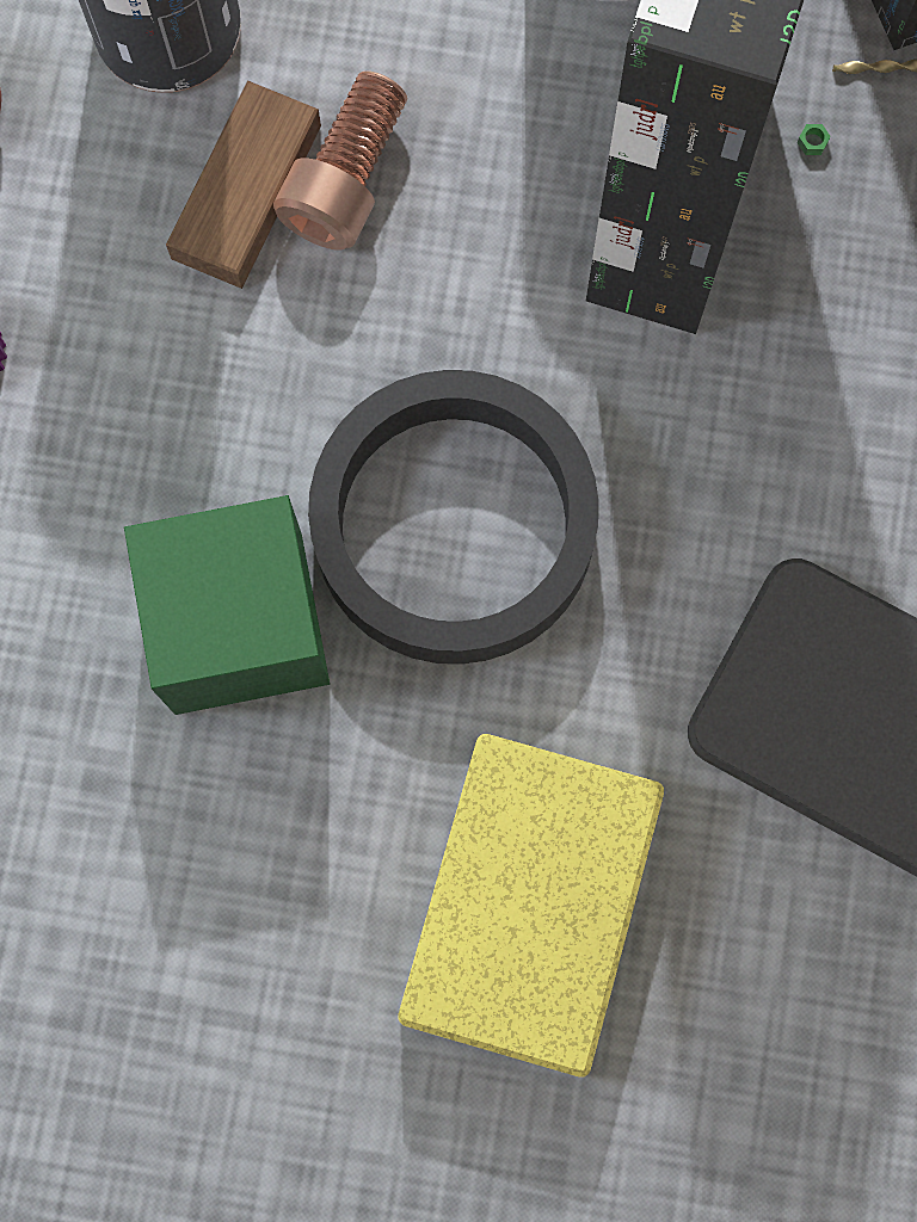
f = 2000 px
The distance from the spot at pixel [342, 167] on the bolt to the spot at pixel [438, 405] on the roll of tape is 8.9 cm.
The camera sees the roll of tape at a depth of 67 cm.
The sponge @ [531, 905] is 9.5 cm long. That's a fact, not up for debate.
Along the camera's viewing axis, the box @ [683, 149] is 56.3 cm out.
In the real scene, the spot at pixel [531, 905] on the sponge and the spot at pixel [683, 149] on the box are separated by 23.6 cm, point to point.
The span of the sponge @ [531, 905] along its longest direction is 9.5 cm.
